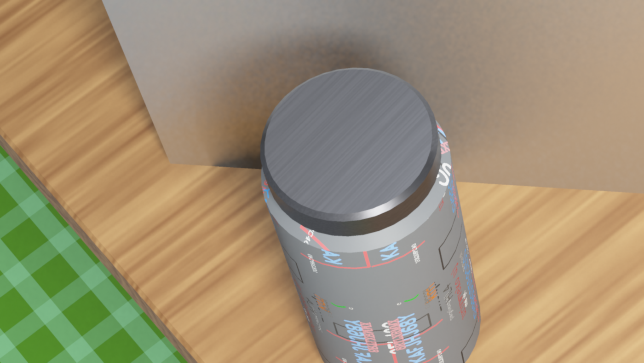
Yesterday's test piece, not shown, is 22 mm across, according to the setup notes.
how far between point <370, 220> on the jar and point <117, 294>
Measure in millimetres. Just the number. 1185
